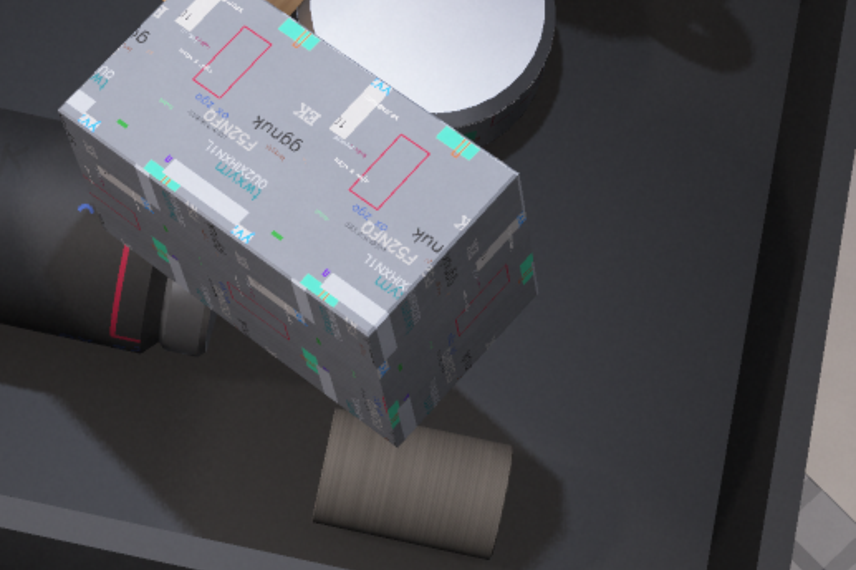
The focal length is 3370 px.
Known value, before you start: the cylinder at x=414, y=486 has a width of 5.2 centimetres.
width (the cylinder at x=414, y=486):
5.2 centimetres
